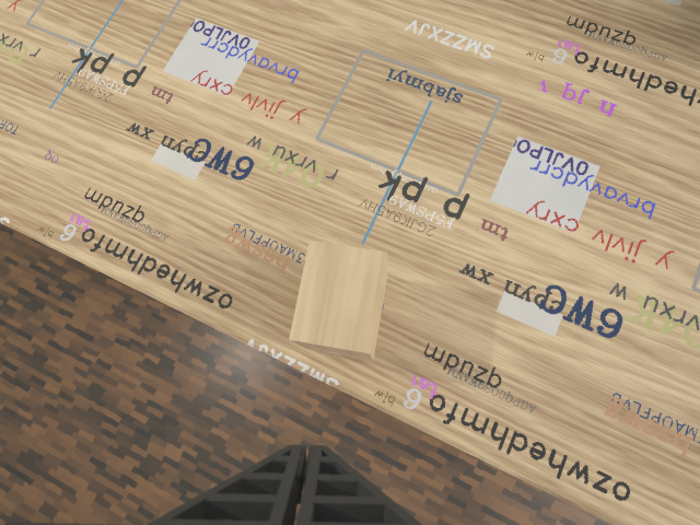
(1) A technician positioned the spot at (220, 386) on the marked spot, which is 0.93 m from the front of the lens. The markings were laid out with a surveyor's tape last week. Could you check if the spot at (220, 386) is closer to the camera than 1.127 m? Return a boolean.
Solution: True
